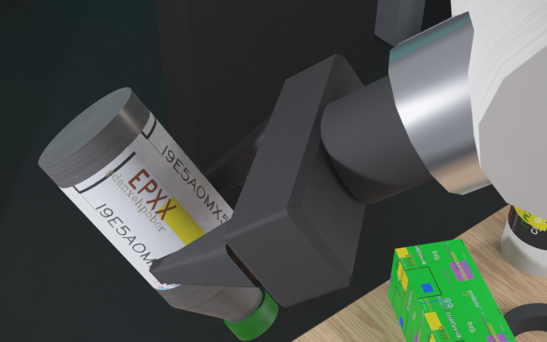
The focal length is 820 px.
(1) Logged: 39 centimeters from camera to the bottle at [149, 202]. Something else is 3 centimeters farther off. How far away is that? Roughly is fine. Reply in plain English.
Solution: Going by the figure you gave, it's 42 centimeters.
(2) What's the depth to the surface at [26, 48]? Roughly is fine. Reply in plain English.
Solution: 266 centimeters.
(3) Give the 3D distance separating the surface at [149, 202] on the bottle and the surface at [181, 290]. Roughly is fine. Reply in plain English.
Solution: It comes to 5 centimeters.
